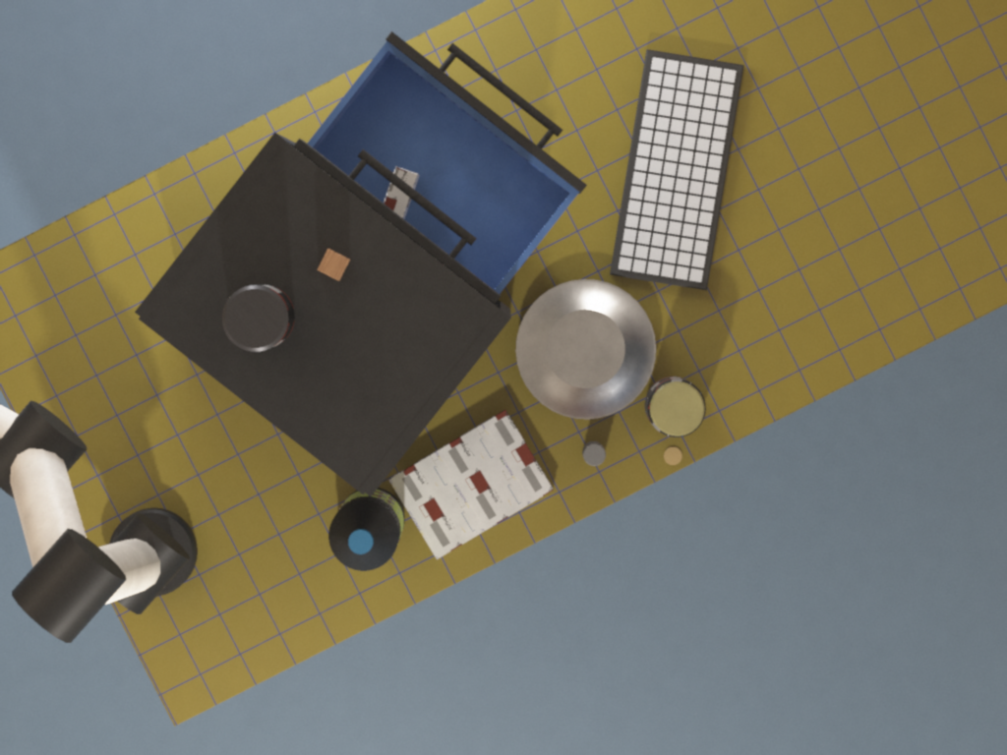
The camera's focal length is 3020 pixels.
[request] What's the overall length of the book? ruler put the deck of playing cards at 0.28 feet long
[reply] 0.6 feet
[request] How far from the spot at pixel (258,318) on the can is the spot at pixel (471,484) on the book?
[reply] 2.3 feet
